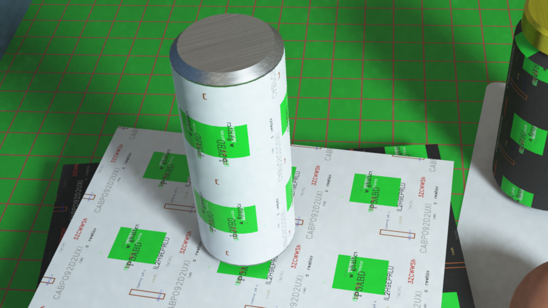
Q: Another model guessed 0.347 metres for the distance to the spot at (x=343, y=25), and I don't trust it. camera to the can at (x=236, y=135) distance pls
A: Roughly 0.401 metres
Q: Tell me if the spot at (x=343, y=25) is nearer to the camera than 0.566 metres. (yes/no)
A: No
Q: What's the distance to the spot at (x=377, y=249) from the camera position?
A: Roughly 0.476 metres
